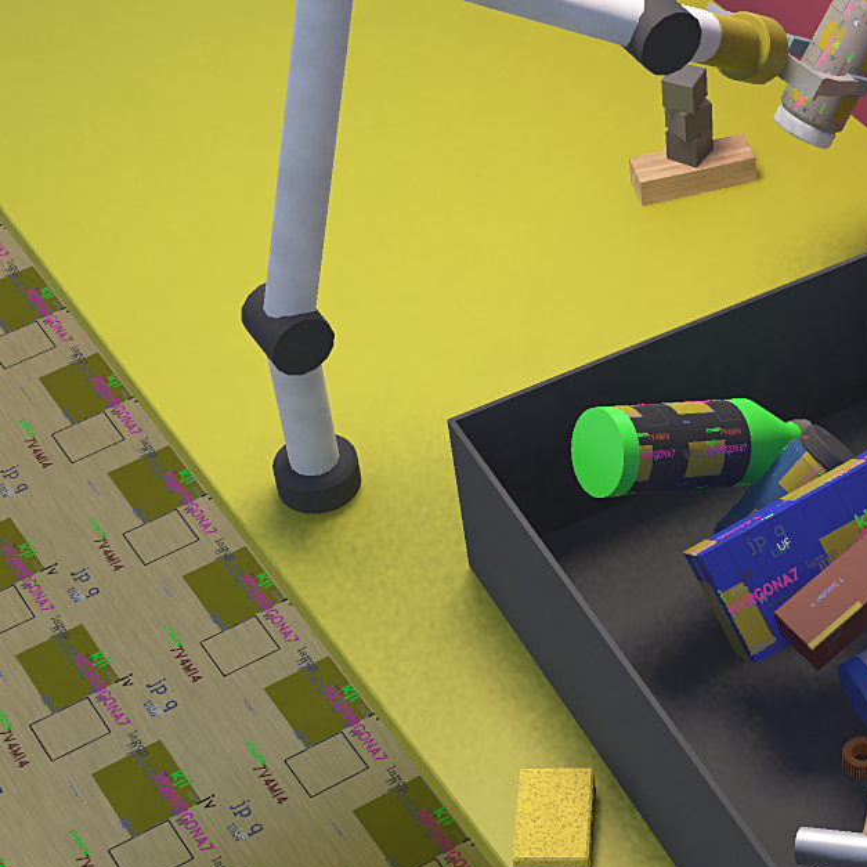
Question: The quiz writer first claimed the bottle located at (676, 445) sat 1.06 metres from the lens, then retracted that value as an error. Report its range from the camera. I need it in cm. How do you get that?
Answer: Actual span ≈ 6.7 cm
Edge pixels: (688, 402), (694, 488)
Span in the image = √((694 − 688)² + (488 − 402)²) = 86 px
Focal length ≈ 2600 px
Distance from the camera = focal length × actual span / span in the image = 2600 × 6.7 / 86 = 202.6 cm
